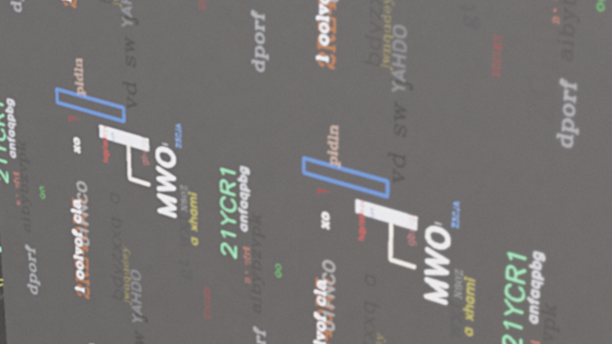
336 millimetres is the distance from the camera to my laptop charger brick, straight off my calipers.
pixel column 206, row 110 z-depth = 326 millimetres
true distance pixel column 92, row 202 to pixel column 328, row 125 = 70 millimetres
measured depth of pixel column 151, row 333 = 355 millimetres
